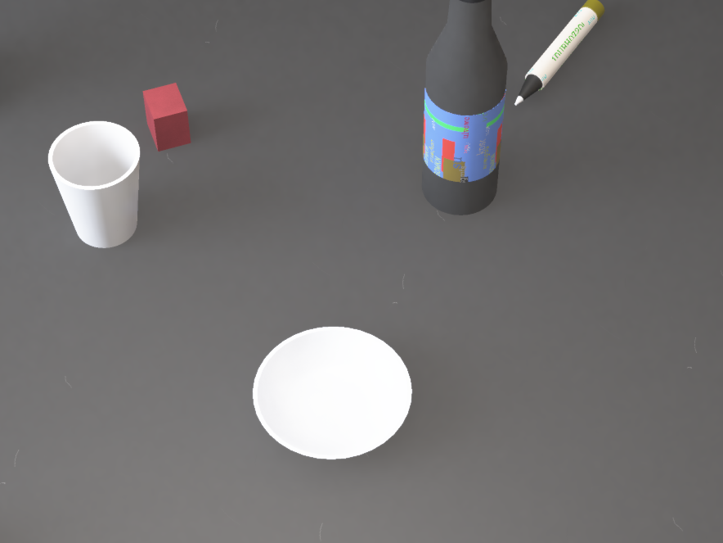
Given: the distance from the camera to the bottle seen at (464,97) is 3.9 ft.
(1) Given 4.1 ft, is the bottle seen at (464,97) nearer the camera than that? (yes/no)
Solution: Yes
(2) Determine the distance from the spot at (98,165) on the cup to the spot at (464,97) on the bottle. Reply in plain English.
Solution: I get 0.9 ft.
